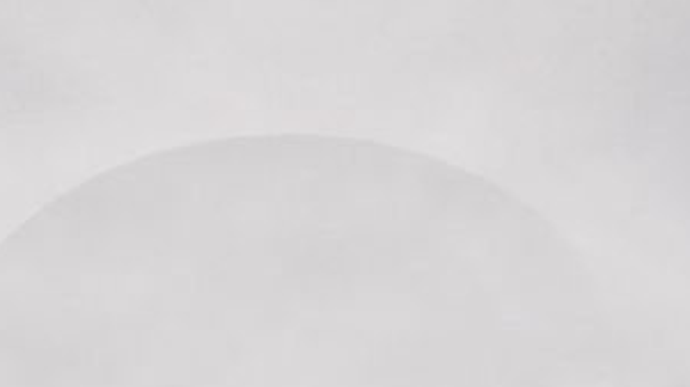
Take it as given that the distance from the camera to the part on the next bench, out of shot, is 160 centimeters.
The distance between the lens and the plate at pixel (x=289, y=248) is 18.3 centimeters.
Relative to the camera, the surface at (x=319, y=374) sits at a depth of 20.5 centimeters.
